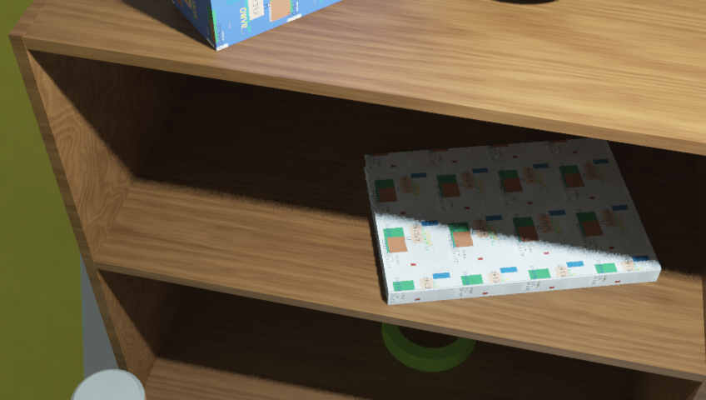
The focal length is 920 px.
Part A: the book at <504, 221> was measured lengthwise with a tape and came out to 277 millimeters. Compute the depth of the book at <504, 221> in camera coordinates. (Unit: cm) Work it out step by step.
True size: about 27.7 cm, as given
Edges: (374, 229), (635, 206)
Size in the image = sqrt((635 - 374)^2 + (229 - 206)^2) = 262 px
Distance = focal length * true size / size in the image = 920 * 27.7 / 262 = 97.3 cm
